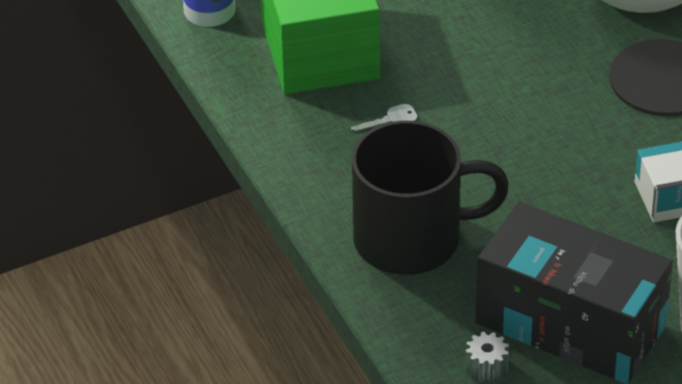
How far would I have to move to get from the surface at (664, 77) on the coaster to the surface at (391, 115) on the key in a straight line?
Estimated: 22 centimetres.
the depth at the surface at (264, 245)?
It's roughly 330 centimetres from the lens.
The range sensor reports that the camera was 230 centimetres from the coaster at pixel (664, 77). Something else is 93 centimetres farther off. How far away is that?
That would be 323 centimetres.
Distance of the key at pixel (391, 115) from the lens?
The depth is 227 centimetres.
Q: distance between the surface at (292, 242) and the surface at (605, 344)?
I get 28 centimetres.
